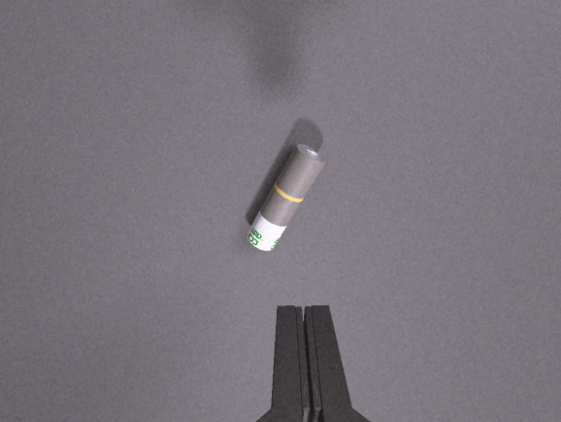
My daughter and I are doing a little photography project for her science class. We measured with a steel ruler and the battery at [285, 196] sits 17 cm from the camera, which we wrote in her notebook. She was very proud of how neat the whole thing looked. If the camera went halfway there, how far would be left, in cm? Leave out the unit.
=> 8.5
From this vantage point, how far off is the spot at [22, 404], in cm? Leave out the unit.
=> 25
